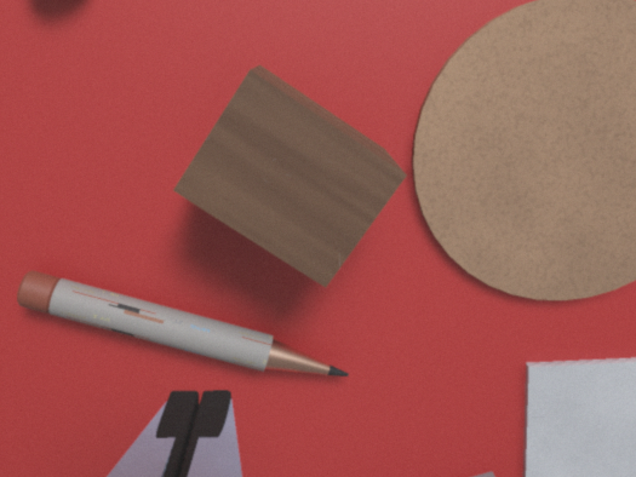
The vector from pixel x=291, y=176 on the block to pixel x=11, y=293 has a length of 11 centimetres.
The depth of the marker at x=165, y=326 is 21 centimetres.
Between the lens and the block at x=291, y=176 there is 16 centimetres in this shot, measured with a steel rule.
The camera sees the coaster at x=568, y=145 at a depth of 20 centimetres.
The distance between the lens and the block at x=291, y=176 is 16 centimetres.
